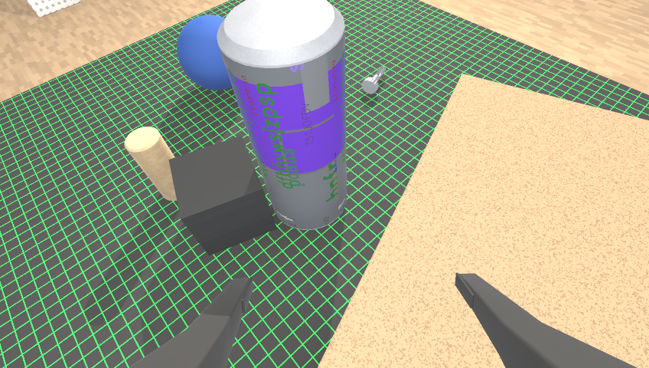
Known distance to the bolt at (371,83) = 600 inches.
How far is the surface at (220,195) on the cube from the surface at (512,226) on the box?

6.2 inches

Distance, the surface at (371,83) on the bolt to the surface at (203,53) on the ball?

5.6 inches

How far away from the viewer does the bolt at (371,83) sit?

That 600 inches doesn't fit this picture. I'd estimate 11.9 inches.

